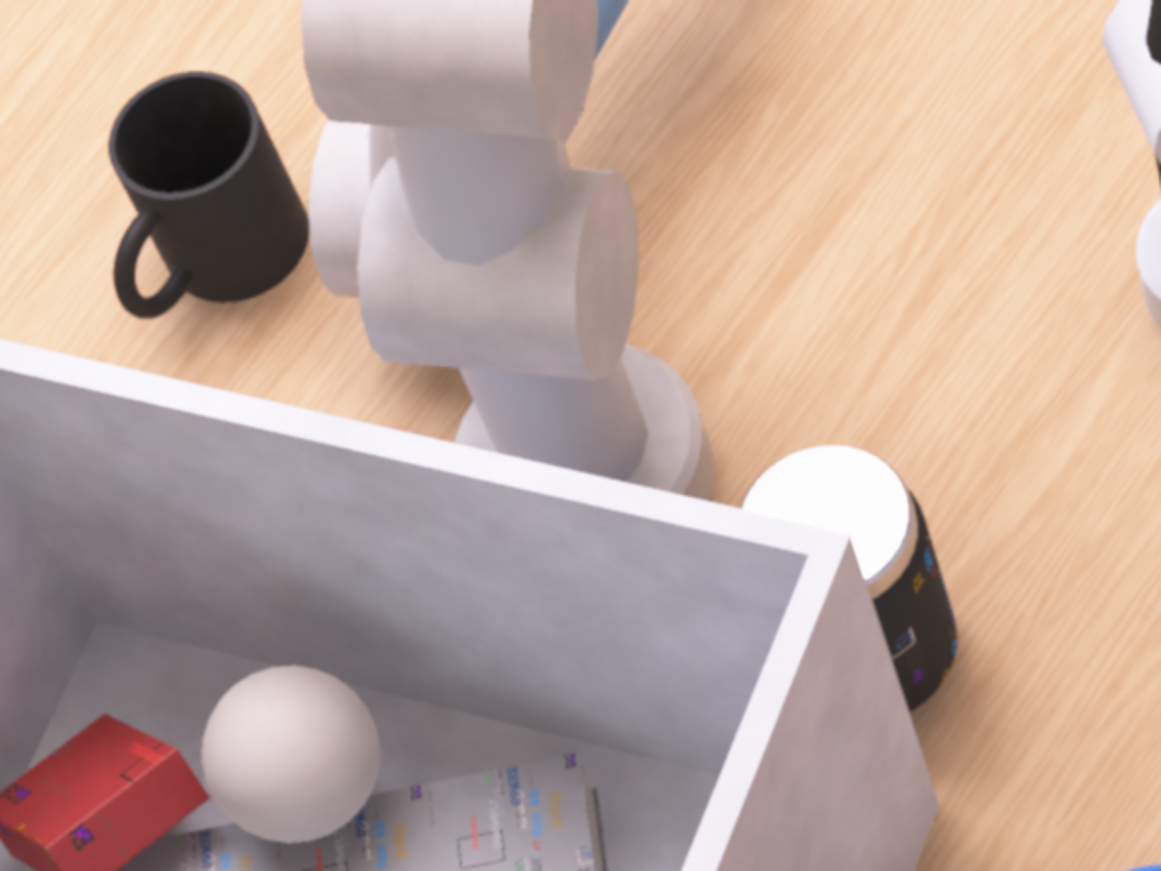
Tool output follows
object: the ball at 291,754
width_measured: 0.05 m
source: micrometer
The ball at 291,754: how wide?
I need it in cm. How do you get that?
Physical size ≈ 5.0 cm (given)
So the width is 5.0 cm.
